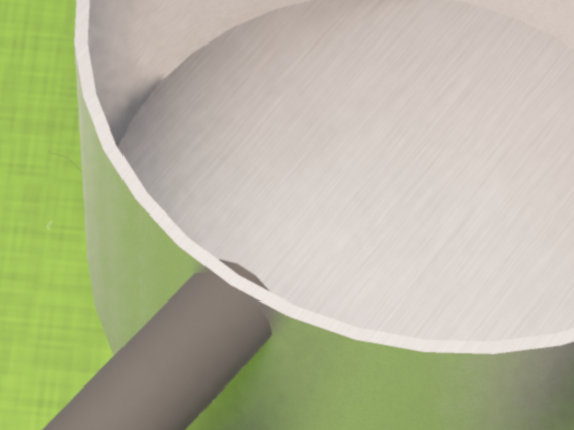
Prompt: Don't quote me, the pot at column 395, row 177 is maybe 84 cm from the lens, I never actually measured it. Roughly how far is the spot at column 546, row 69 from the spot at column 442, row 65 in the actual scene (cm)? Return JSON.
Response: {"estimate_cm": 2.9}

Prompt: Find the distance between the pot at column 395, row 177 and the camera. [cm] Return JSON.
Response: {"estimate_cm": 65.7}

